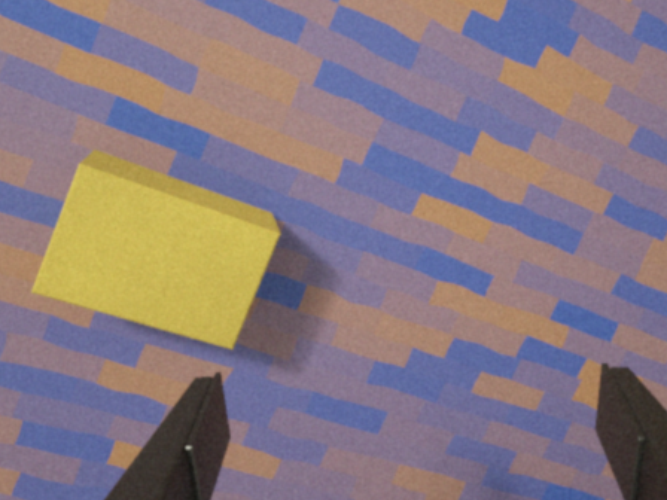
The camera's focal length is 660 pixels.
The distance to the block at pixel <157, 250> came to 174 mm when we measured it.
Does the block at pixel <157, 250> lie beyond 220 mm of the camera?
No
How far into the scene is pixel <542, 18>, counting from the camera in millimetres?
Around 201 mm
